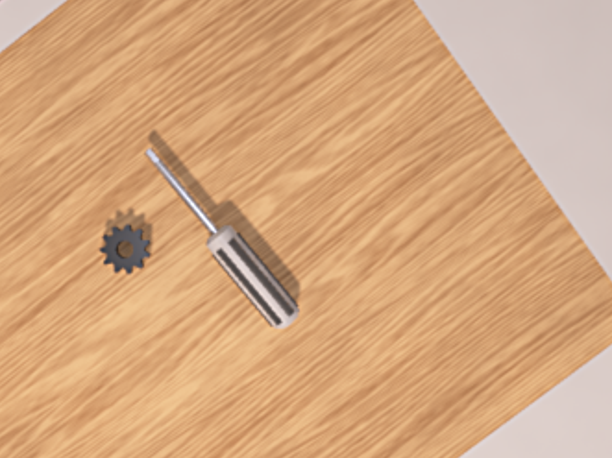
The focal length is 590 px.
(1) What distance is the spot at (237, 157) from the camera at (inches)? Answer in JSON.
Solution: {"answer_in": 16}
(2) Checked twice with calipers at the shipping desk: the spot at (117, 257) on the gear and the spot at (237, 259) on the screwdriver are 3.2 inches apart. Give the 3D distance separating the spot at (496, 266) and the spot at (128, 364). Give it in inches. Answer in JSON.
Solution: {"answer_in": 10.6}
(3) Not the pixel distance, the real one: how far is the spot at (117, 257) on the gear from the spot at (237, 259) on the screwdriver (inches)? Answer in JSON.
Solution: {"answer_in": 3.2}
